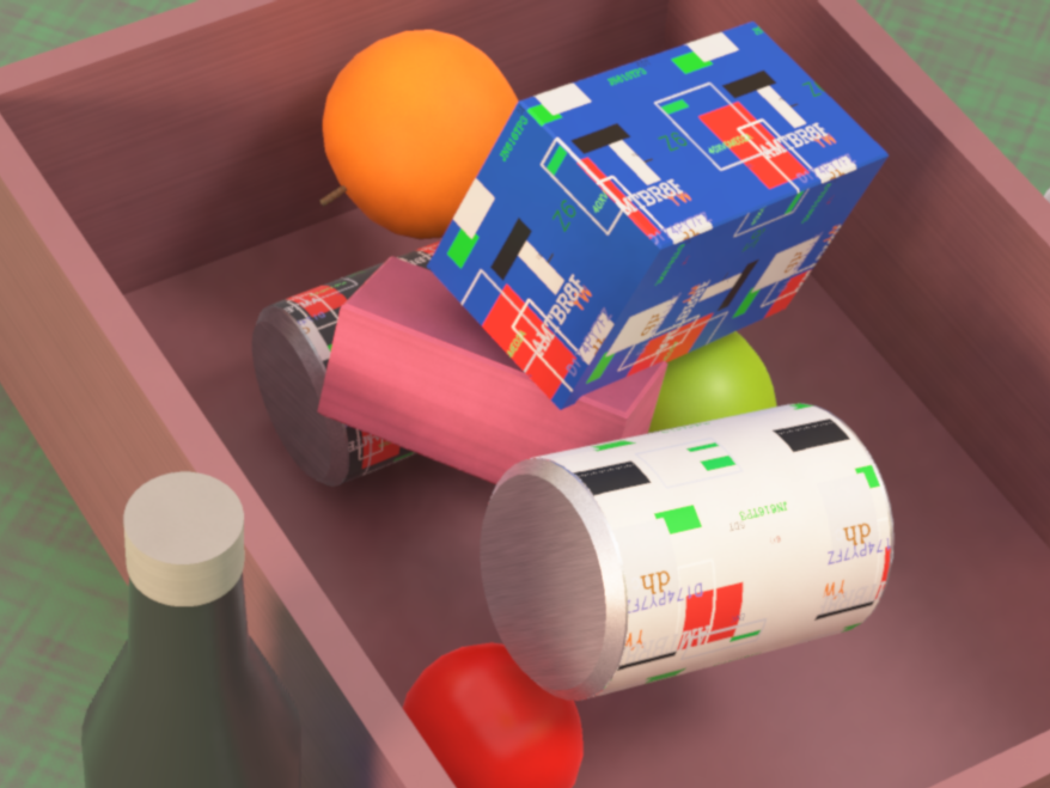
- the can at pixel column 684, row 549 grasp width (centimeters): 7
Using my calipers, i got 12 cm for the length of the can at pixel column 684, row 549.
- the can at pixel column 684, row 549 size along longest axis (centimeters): 12
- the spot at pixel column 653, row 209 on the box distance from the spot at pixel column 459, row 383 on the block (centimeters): 9
